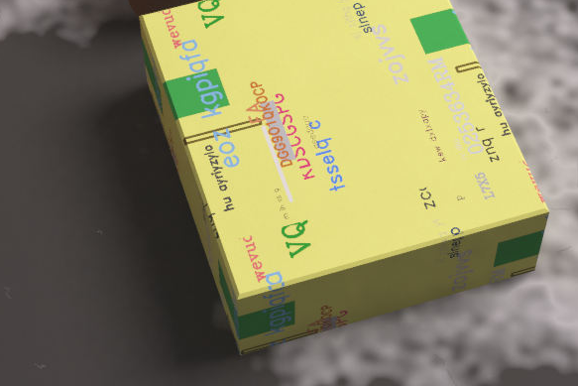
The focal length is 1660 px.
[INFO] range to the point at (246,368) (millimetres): 393
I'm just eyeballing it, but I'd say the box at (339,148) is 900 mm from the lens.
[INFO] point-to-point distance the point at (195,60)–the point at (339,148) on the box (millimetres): 43
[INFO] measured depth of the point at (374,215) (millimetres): 382
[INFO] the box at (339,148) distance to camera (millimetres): 391
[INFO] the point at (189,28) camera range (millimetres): 411
